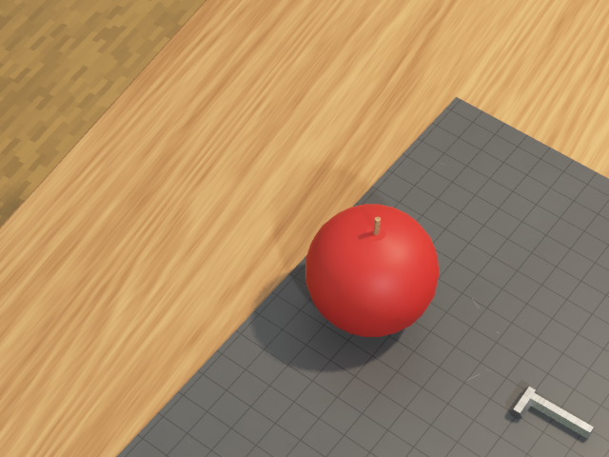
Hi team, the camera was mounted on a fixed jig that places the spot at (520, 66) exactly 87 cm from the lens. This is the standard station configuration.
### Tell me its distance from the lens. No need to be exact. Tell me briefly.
From what you told me, 87 cm.

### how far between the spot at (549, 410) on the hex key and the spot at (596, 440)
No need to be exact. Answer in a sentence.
It comes to 3 cm.

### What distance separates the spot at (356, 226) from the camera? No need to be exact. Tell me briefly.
Depth: 70 cm.

